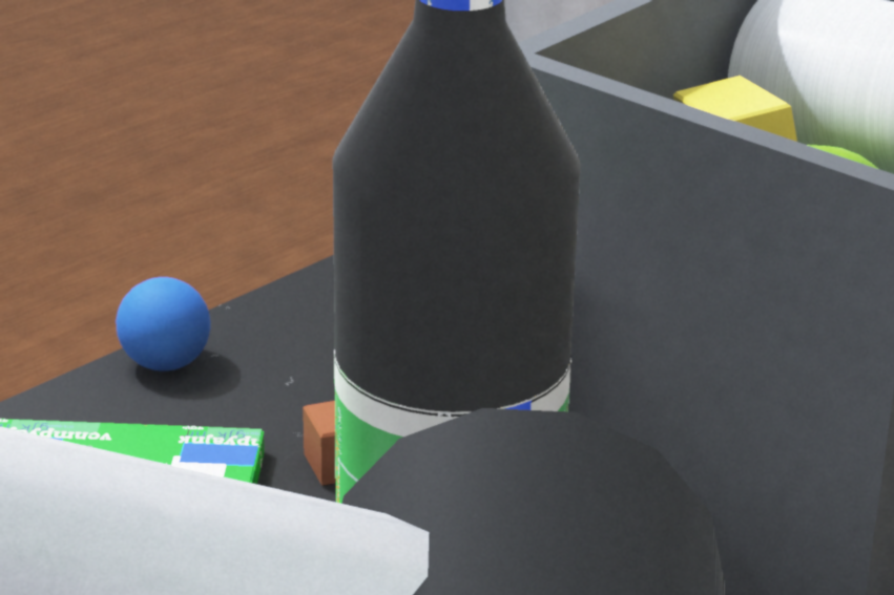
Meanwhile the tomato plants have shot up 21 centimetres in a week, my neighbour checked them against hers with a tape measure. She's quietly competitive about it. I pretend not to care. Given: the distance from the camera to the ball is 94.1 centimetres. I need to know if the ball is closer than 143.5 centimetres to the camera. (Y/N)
Y.
